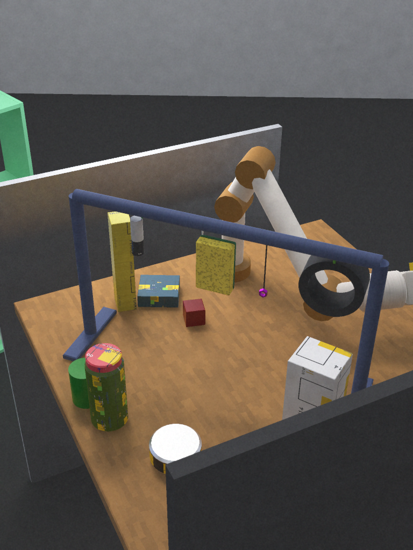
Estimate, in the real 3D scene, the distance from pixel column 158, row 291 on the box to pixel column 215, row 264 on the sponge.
13.5in
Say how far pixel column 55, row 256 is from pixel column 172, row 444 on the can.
29.7in
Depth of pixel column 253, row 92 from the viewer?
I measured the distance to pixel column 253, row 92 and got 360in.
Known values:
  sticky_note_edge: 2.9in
360in
